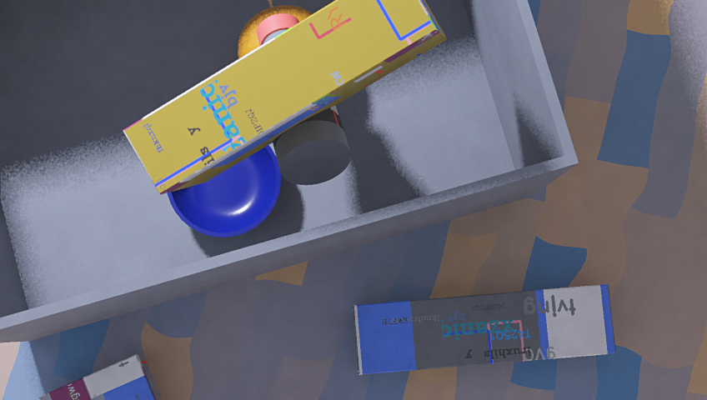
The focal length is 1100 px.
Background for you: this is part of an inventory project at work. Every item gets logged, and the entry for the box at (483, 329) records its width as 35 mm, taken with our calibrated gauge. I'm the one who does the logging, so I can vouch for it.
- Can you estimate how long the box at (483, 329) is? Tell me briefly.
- The span of the box at (483, 329) along its longest direction is 132 mm.
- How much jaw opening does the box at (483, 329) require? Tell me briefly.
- The width across the box at (483, 329) works out to 35 mm.
